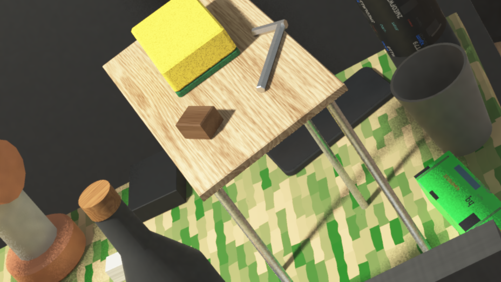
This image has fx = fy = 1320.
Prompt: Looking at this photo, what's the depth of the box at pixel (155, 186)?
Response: That's 154.3 centimeters.

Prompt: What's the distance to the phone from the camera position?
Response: Depth: 149 centimeters.

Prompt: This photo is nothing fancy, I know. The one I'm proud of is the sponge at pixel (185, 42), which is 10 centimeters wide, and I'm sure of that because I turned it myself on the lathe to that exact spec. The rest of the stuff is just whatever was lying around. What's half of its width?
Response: That would be 5 centimeters.

